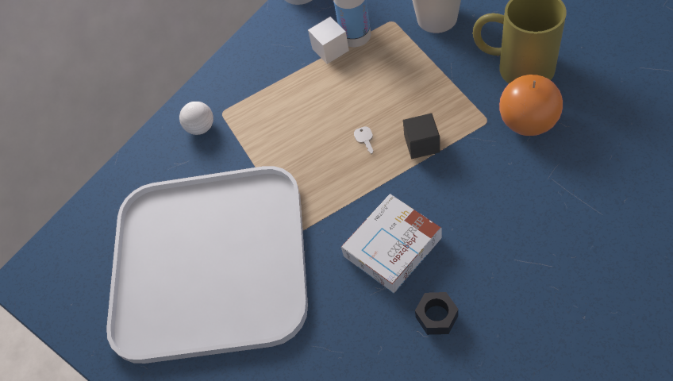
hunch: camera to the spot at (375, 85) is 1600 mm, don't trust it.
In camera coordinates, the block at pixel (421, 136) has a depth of 806 mm.
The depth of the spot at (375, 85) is 902 mm.
